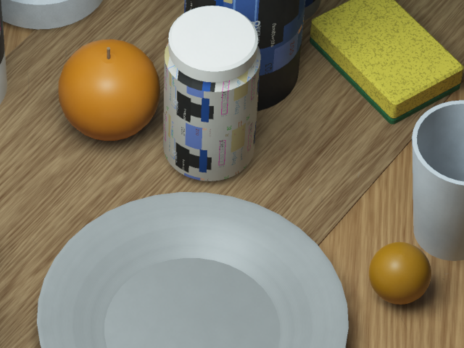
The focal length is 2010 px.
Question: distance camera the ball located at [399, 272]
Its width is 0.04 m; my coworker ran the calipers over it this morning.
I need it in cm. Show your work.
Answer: True size = 4.0 cm (as stated)
Endpoints: (369, 273), (431, 273)
Size in the image = 431 - 369 = 62 px
Depth = focal length * true size / size in the image = 2010 * 4.0 / 62 = 129.7 cm
